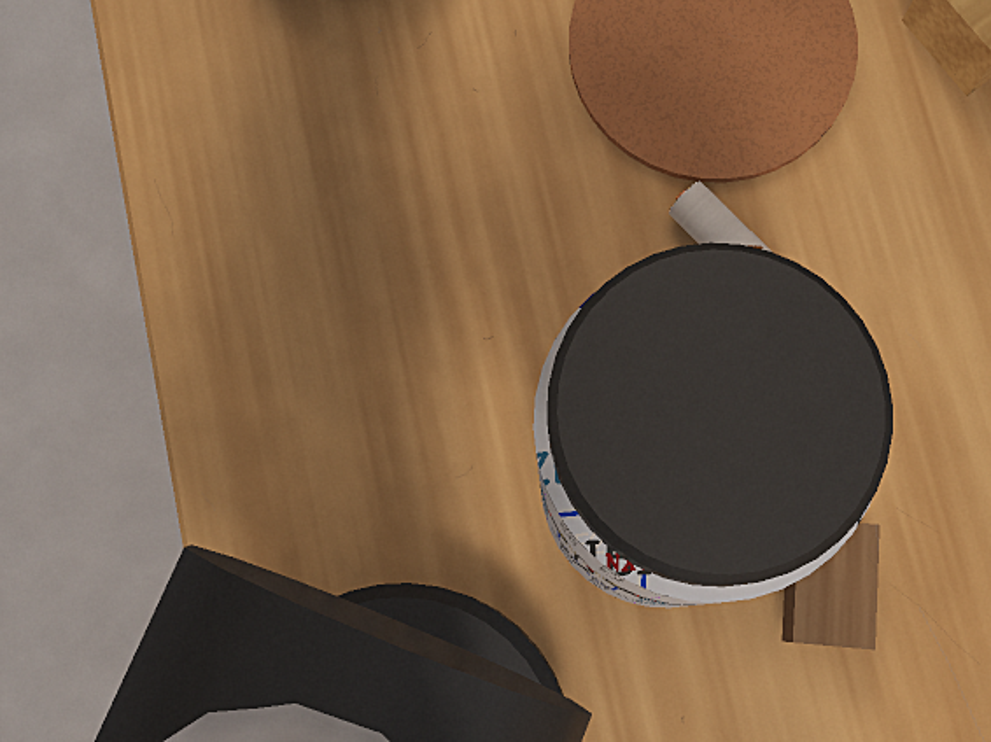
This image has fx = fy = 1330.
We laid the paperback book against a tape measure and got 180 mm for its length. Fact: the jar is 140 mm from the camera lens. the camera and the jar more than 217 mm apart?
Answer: No
